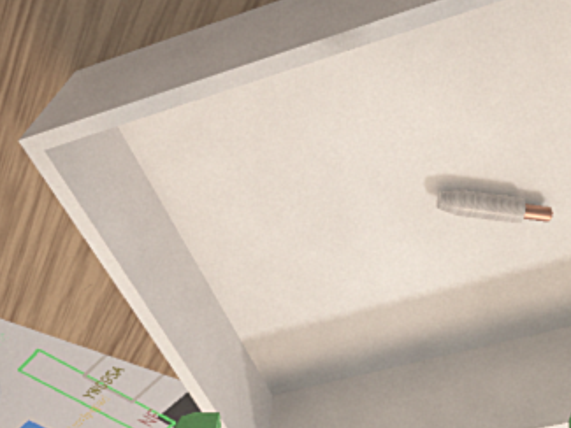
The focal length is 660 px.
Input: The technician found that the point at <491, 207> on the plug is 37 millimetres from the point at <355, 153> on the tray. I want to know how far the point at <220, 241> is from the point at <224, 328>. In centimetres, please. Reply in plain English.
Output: From the point at <220, 241> to the point at <224, 328> it is 2.8 centimeters.
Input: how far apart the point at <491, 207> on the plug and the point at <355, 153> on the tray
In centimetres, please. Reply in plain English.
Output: Measured in 3D, the distance from the point at <491, 207> on the plug to the point at <355, 153> on the tray is 3.7 centimeters.
